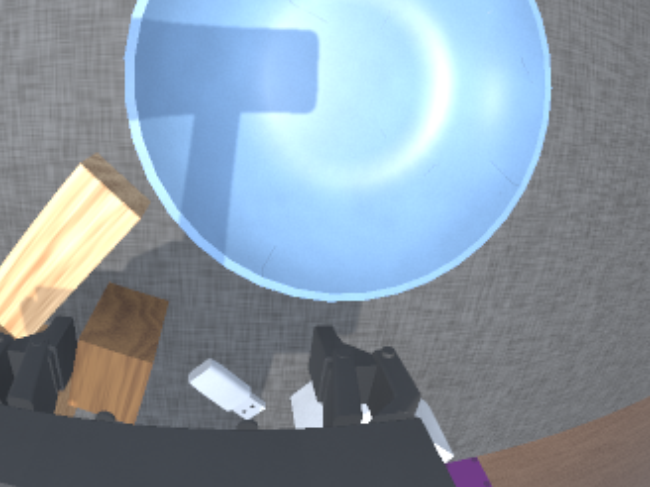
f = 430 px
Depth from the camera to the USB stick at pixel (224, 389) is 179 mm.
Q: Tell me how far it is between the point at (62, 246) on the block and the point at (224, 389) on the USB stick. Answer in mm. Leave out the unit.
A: 94
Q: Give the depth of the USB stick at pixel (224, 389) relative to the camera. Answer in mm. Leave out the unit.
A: 179
